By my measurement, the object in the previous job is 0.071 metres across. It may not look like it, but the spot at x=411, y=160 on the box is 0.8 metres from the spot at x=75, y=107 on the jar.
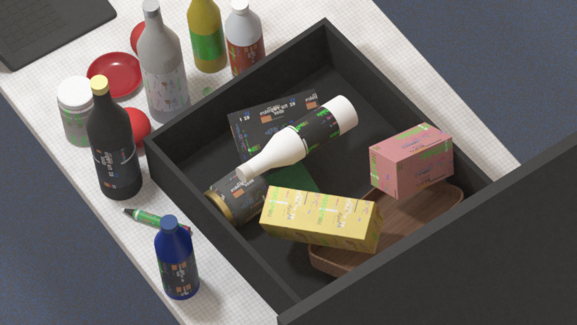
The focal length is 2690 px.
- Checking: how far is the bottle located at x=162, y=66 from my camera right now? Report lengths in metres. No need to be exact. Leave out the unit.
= 6.1
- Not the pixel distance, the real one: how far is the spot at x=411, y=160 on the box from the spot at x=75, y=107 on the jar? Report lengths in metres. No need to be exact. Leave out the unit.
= 0.8
